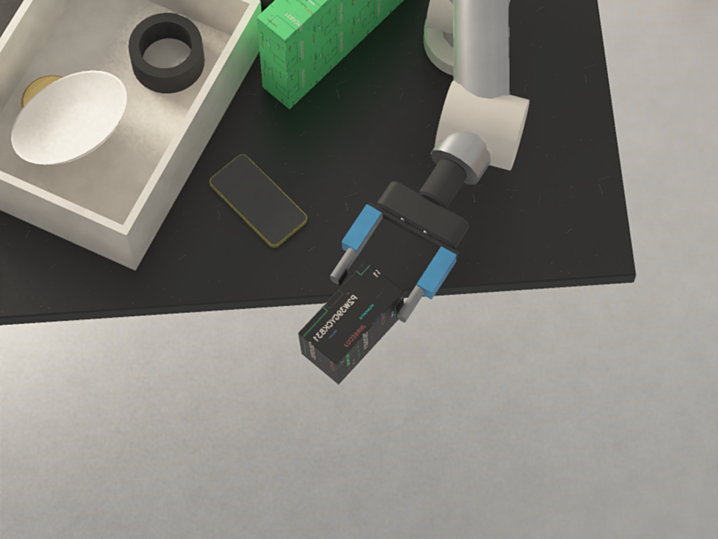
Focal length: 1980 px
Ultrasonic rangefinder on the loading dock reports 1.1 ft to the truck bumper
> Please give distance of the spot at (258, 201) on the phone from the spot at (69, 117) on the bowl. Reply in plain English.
About 1 ft apart.
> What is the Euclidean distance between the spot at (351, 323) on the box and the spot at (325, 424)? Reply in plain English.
The distance is about 3.7 ft.
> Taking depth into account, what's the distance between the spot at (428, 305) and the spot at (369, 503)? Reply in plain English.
Around 1.3 ft.
